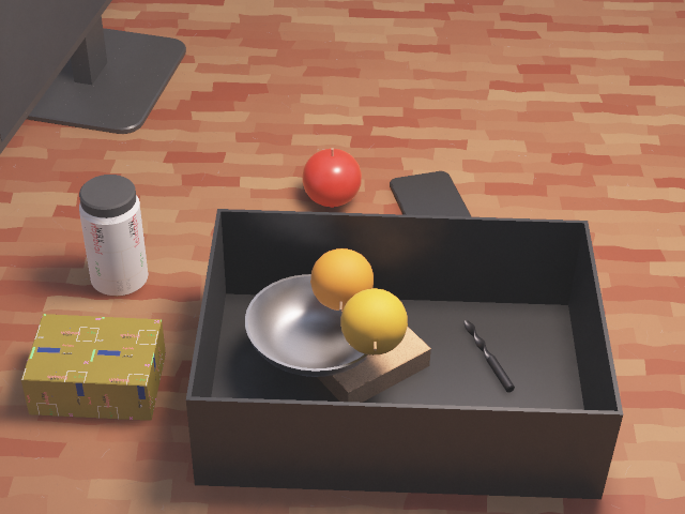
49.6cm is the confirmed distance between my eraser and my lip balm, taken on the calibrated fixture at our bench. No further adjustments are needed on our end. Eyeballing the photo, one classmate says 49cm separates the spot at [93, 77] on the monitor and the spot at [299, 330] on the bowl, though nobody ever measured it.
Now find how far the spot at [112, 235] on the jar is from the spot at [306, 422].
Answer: Roughly 32.5cm.
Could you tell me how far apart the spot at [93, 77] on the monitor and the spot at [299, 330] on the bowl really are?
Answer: Roughly 55.7cm.
